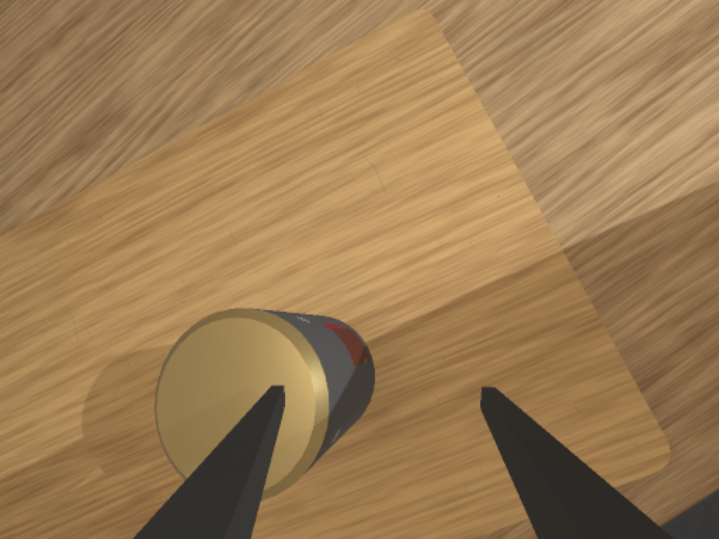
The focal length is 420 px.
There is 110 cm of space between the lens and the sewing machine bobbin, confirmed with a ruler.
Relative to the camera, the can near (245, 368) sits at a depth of 16.3 cm.
